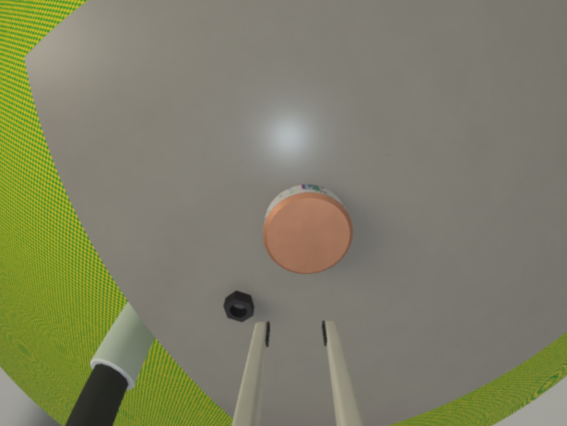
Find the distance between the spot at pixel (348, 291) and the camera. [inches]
12.6 in
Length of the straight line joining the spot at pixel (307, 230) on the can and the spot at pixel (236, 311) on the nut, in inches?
5.8 in
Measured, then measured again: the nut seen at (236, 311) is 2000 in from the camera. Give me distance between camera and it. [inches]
That 2000 in doesn't fit this picture. I'd estimate 12.7 in.
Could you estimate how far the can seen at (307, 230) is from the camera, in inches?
9.9 in
